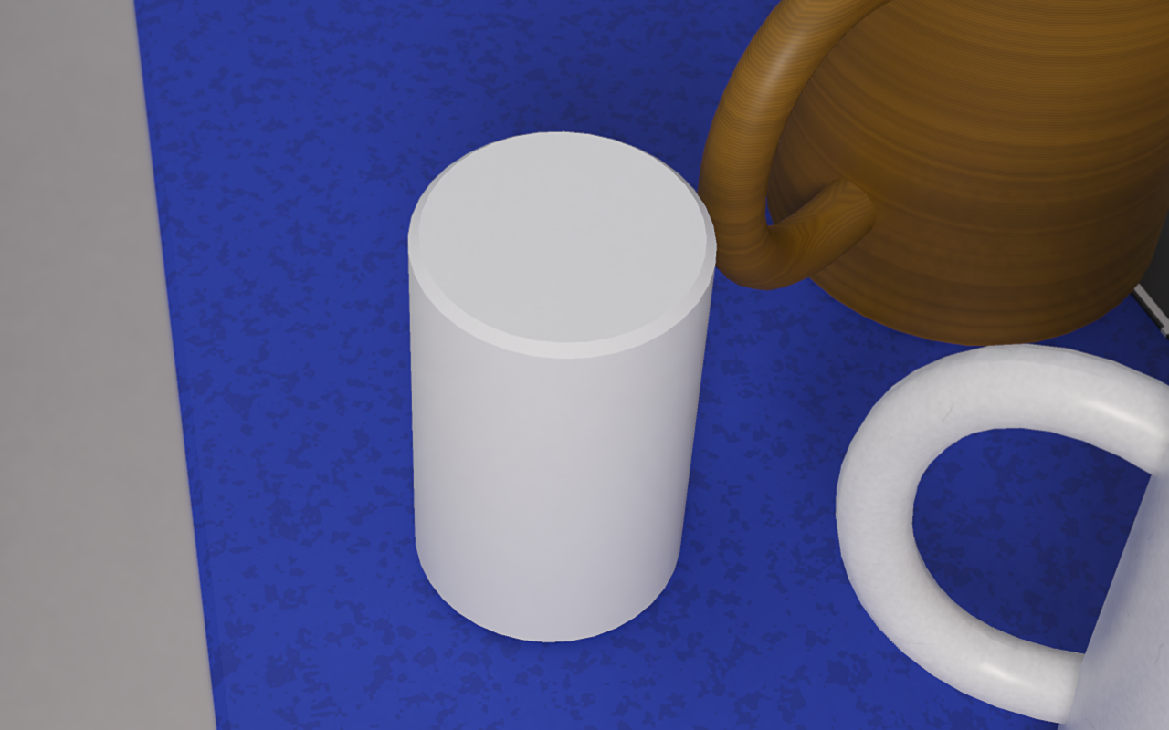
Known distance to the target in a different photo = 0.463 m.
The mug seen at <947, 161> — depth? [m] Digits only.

0.361

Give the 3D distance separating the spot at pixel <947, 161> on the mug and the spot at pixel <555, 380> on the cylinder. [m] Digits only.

0.089

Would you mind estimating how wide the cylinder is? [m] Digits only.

0.039

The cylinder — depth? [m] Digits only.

0.304

